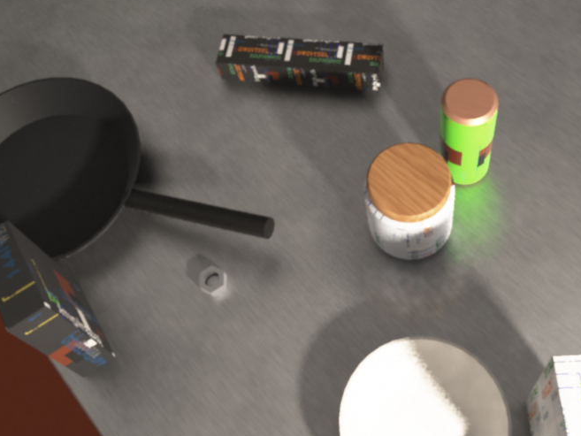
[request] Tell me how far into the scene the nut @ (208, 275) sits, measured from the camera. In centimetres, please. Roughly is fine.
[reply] 81 centimetres
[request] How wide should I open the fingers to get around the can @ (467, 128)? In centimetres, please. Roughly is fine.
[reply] 5 centimetres
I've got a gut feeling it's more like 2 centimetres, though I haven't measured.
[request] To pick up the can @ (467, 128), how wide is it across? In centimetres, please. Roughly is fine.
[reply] 5 centimetres
